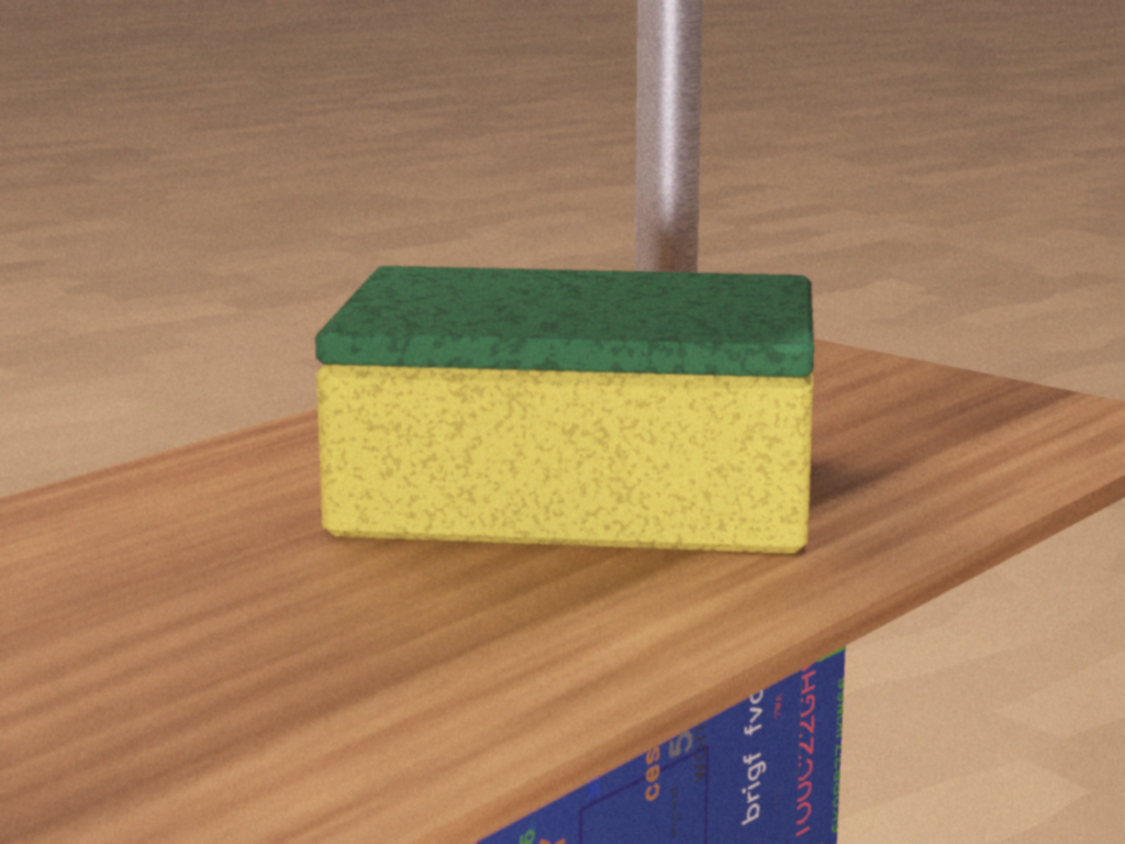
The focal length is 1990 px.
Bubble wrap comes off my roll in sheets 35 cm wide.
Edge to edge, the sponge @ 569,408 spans 8.9 cm.
